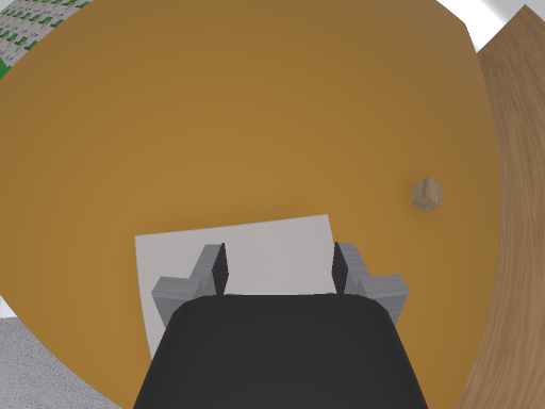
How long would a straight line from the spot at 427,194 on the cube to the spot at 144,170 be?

My estimate is 31.1 cm.

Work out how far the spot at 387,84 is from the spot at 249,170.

Looks like 28 cm.

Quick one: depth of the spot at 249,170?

Roughly 24.7 cm.

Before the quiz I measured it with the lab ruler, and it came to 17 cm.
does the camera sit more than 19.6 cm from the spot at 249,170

no

